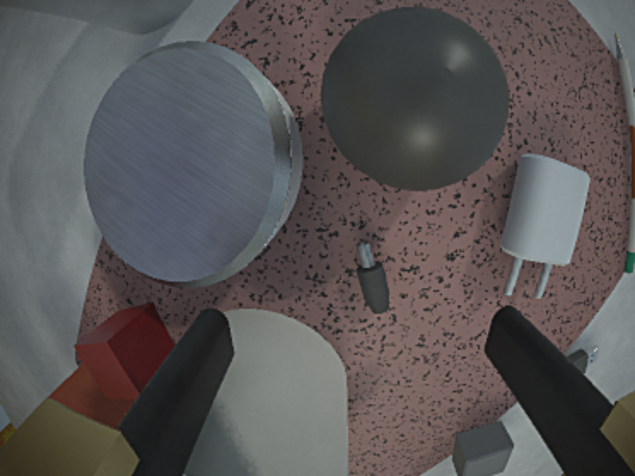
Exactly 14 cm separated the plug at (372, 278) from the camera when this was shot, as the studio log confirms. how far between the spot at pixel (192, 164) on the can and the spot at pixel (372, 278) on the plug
I get 9.5 cm.
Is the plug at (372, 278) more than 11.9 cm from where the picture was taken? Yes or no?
yes
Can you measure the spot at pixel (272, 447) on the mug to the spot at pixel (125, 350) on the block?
10.4 cm
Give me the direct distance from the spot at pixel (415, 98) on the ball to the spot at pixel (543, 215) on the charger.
9.9 cm
